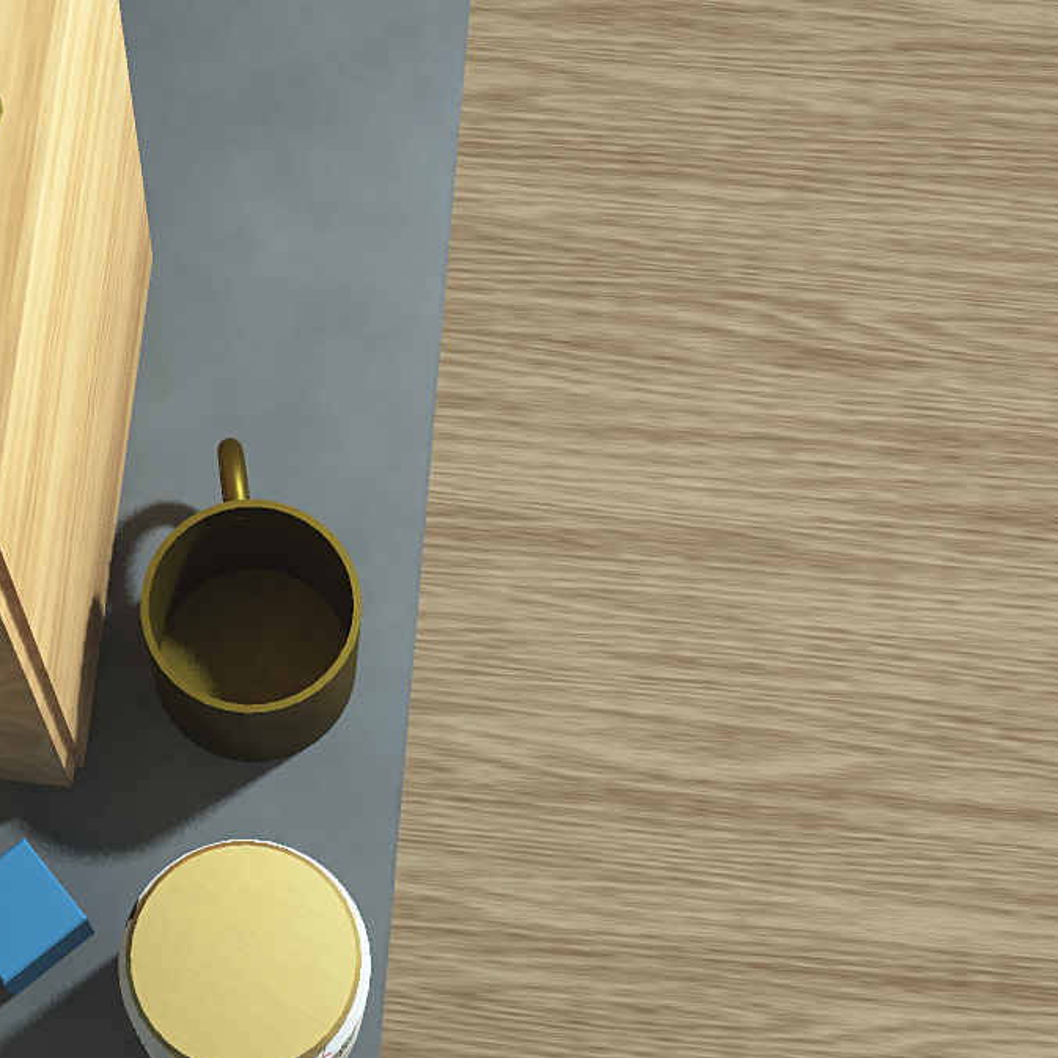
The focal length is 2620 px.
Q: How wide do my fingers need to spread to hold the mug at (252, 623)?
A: approx. 89 millimeters
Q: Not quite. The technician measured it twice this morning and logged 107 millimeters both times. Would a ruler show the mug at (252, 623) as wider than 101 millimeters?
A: yes
